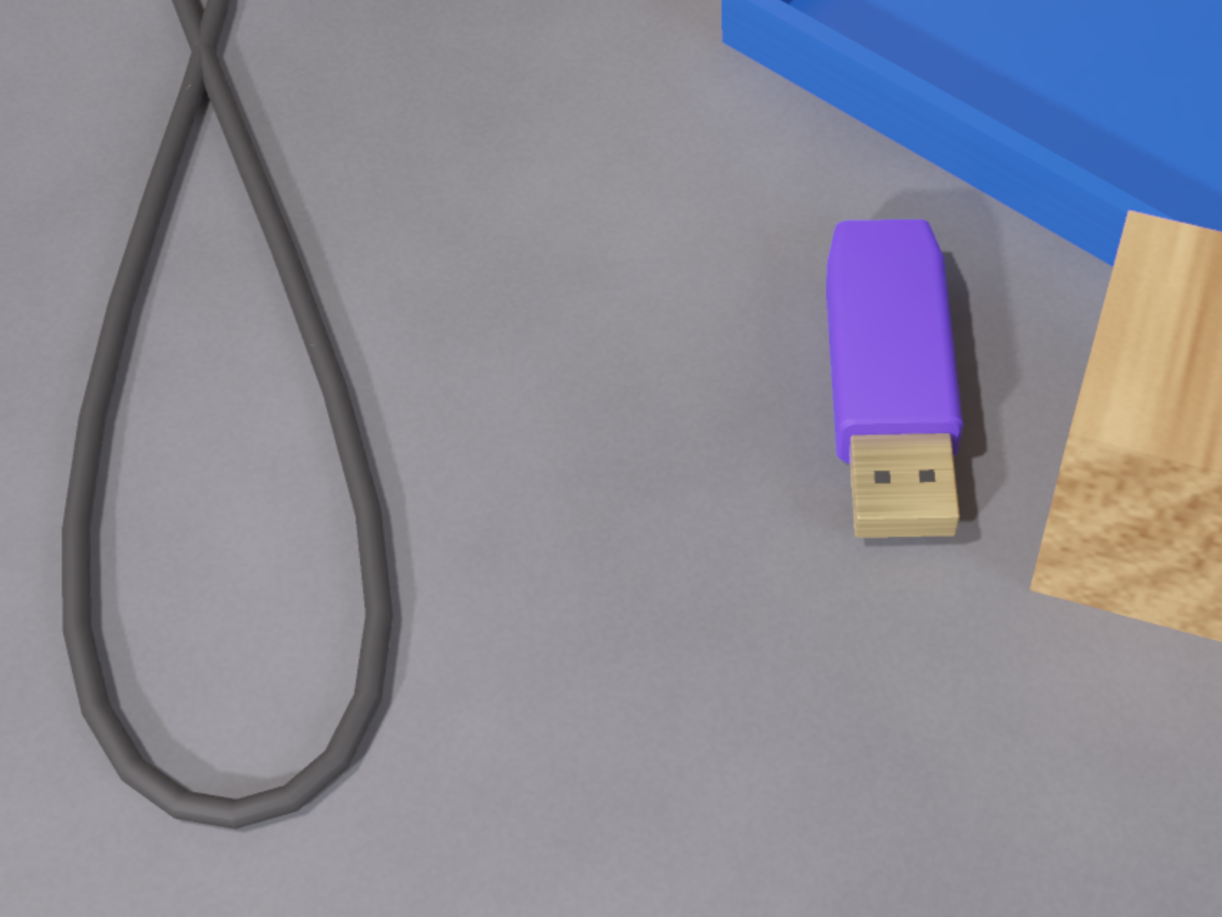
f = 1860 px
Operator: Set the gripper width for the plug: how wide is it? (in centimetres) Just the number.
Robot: 1.5
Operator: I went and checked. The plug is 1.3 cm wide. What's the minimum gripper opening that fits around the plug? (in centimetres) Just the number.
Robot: 1.3
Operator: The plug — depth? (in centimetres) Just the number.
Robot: 19.5
